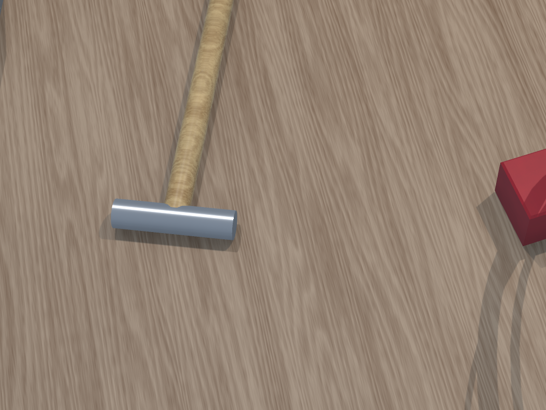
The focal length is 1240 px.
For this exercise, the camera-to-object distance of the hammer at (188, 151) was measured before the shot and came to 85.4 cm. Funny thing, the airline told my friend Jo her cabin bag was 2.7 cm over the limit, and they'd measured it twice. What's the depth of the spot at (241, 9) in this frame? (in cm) Roughly 94.4 cm
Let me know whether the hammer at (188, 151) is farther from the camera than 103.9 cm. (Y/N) N
